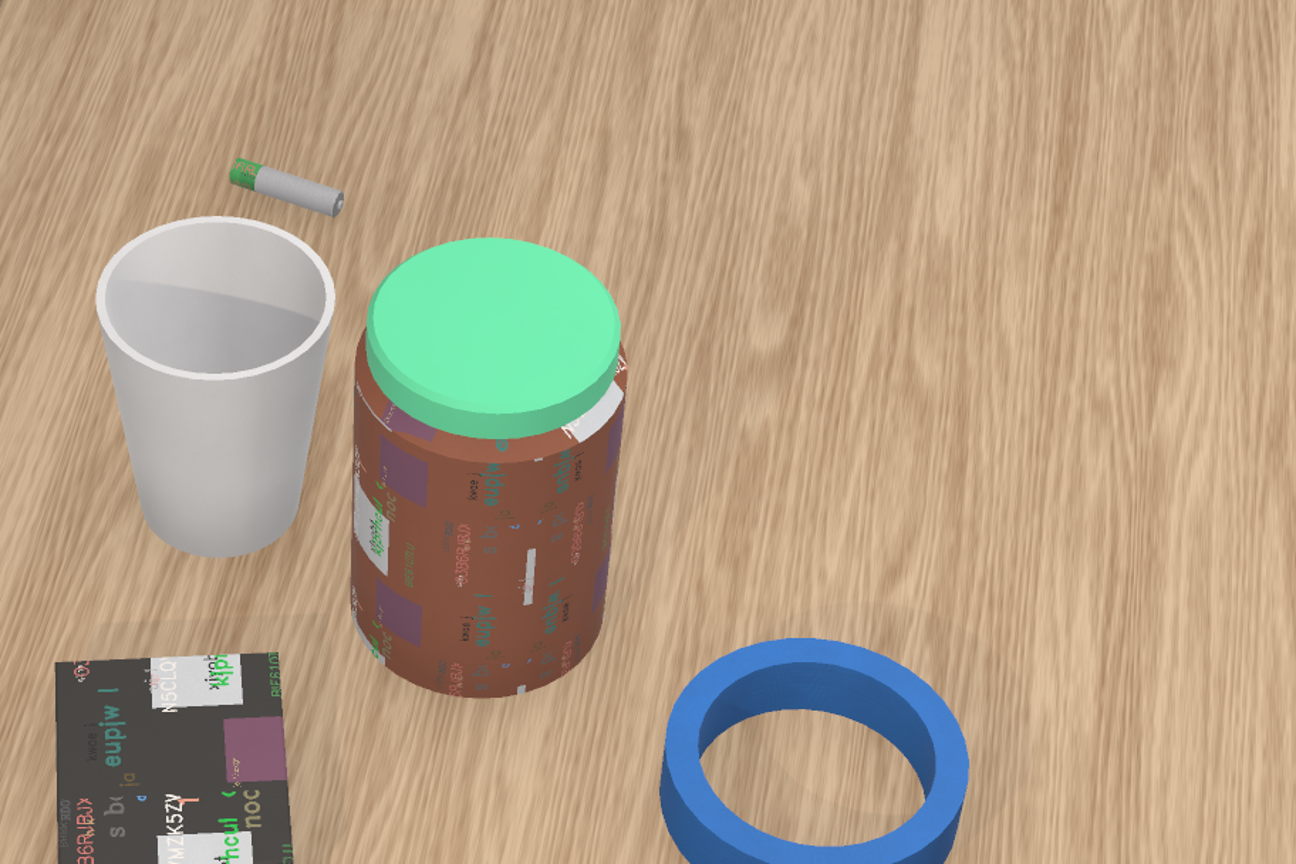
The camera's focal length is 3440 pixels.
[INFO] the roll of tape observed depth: 42.1 in
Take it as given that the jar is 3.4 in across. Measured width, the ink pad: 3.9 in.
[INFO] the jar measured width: 3.4 in
